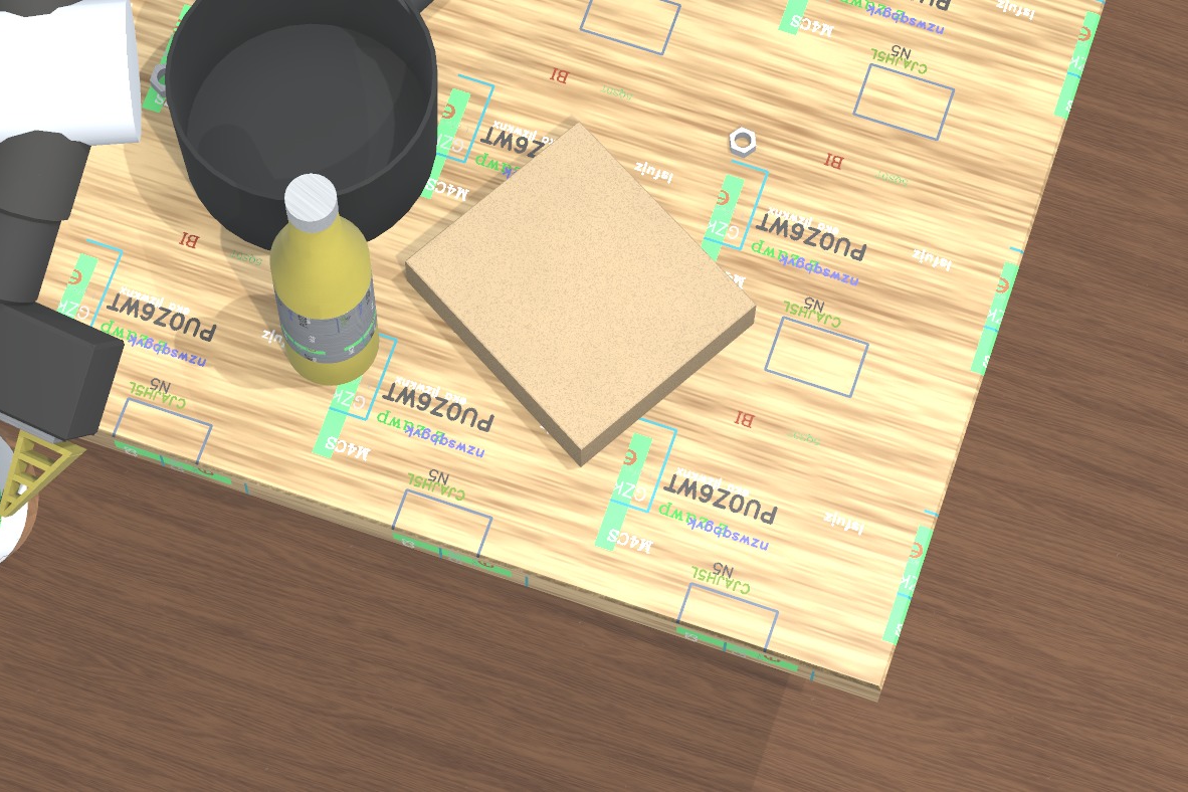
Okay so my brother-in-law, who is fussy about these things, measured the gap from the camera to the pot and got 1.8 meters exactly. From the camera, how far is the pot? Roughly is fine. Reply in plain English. The camera is 1.8 meters from the pot.
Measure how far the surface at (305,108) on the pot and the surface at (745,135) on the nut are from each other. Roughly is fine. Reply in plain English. 0.2 meters
